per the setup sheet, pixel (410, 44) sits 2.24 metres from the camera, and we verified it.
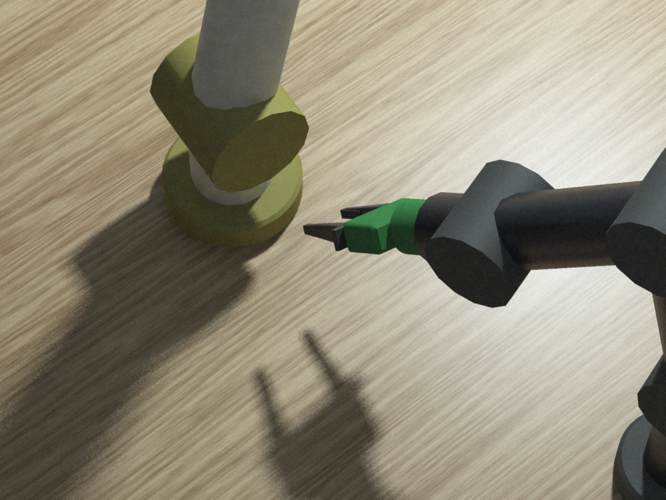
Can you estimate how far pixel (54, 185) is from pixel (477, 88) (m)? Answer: 0.46 metres
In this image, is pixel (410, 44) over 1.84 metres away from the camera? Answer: yep
